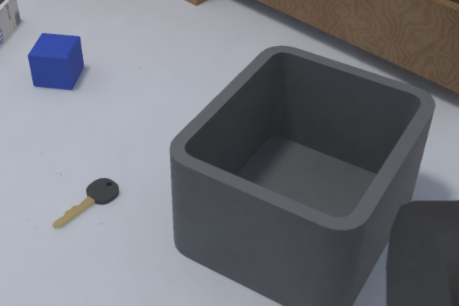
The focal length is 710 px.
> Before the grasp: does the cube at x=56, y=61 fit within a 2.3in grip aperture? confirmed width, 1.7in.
Yes
